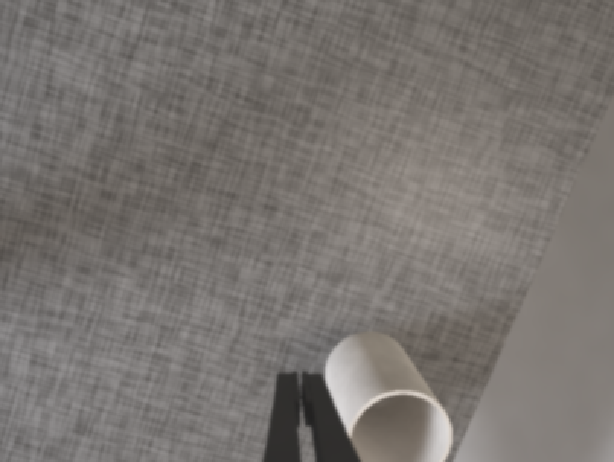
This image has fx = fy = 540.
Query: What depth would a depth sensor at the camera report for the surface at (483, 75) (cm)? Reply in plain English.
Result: 48.4 centimetres, roughly.
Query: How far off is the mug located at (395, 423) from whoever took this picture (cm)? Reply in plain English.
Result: Estimated at 50.8 centimetres.
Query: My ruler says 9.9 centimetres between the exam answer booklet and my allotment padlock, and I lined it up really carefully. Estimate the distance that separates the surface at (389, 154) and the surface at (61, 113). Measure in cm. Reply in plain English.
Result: 28.7 centimetres
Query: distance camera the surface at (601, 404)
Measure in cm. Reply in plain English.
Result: The surface at (601, 404) sits about 86.1 centimetres away.
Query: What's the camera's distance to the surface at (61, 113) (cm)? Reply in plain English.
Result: It's 44.9 centimetres away.
